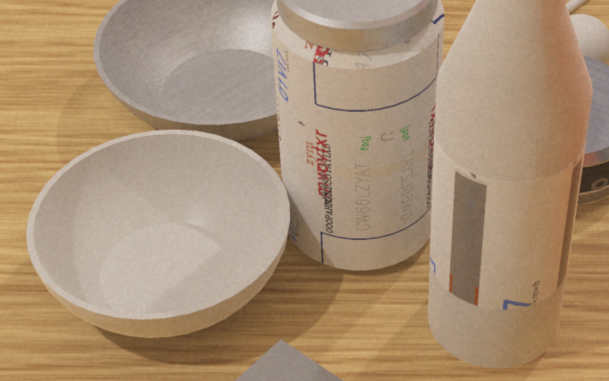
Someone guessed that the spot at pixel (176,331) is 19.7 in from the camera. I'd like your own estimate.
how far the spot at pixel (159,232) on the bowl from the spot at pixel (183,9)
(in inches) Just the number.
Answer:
6
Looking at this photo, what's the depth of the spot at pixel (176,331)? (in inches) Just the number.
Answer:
23.1
